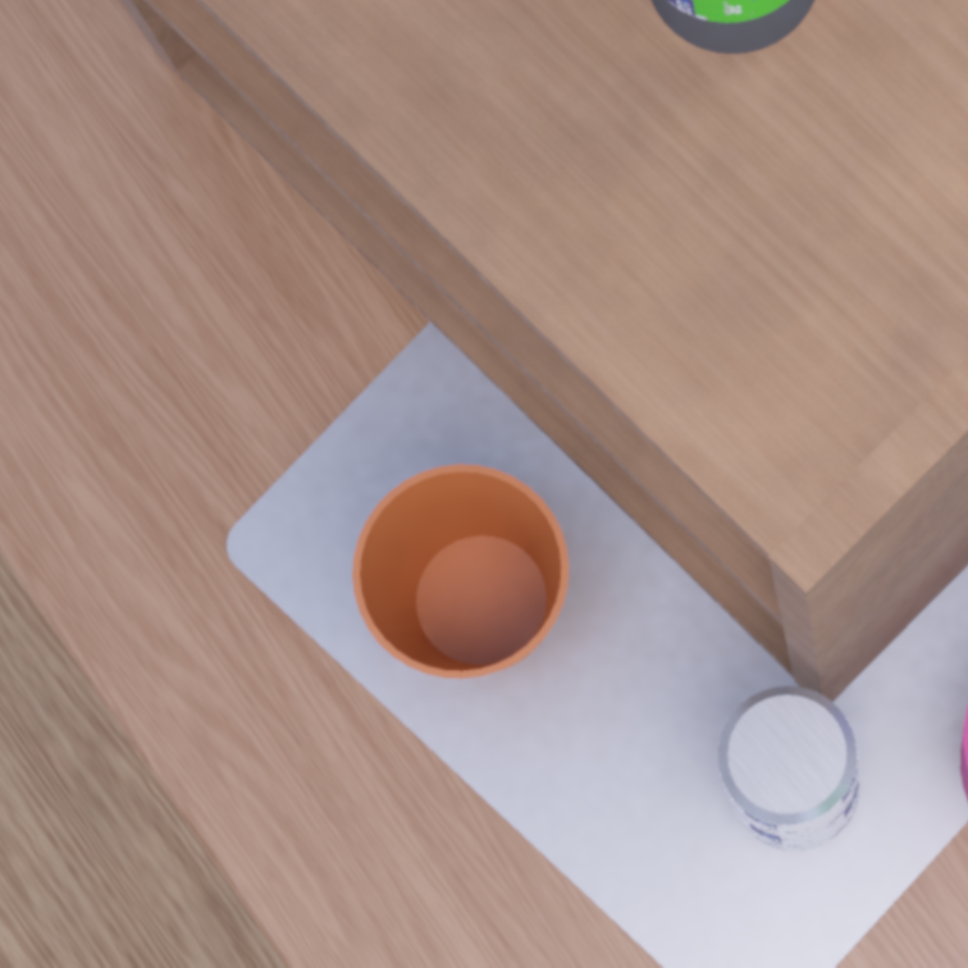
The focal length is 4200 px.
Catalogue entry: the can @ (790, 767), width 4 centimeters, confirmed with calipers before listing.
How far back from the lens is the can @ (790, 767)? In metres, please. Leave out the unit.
1.21
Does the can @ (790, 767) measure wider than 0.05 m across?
no
